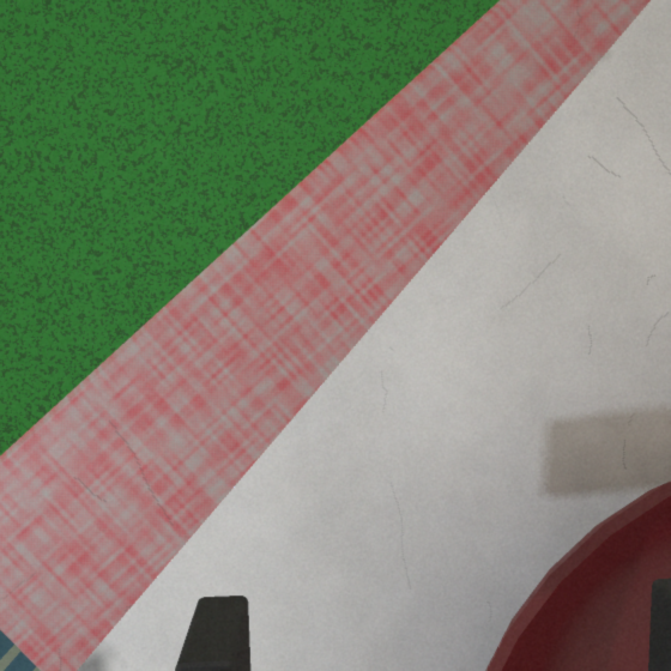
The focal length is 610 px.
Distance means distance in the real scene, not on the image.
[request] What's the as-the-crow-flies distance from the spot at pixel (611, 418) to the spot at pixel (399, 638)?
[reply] 3.8 inches
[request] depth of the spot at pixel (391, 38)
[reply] 38 inches
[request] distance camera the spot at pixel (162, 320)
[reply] 7.3 inches
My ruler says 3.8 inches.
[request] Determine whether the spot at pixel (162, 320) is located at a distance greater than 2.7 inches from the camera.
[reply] Yep
